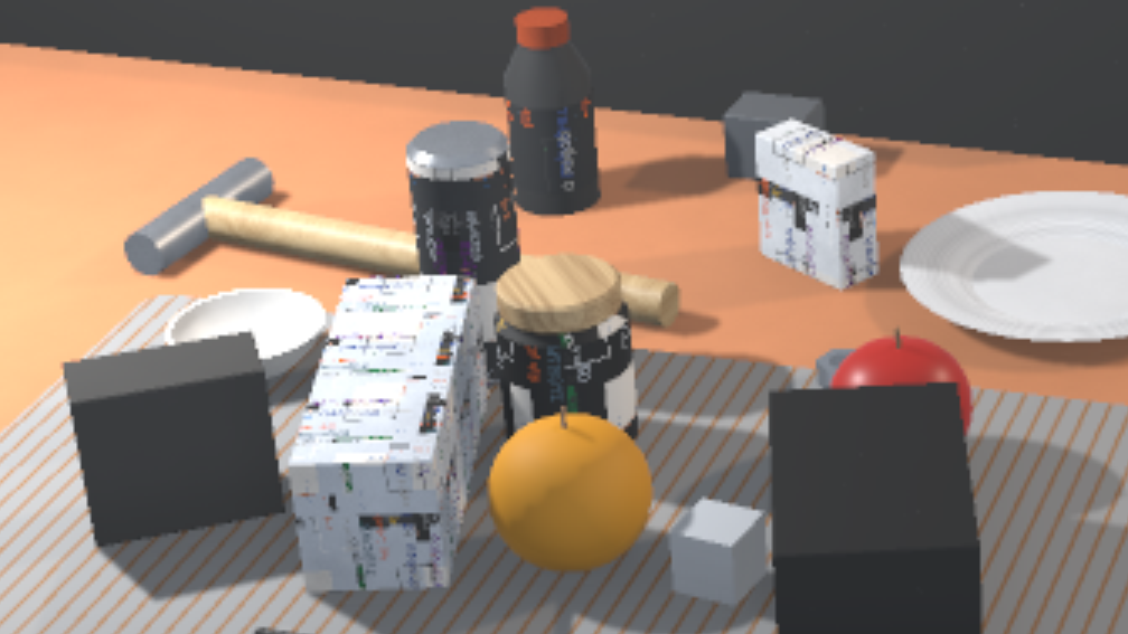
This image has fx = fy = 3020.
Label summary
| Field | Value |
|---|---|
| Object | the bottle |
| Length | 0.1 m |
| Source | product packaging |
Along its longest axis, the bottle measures 0.1 m.
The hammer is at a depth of 1.42 m.
